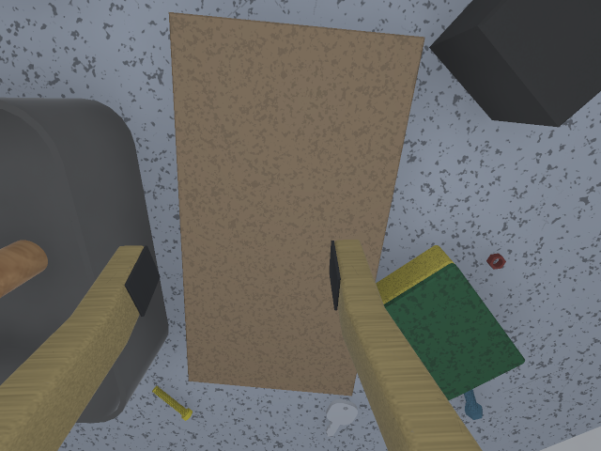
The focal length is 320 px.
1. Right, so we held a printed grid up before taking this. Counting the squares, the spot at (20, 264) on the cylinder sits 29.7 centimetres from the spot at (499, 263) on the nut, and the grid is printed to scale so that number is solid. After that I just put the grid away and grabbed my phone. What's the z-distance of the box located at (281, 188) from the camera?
Depth: 15.5 centimetres.
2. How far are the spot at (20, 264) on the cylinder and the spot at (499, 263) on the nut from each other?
That's given as 29.7 centimetres.
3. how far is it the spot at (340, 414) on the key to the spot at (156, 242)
19.5 centimetres
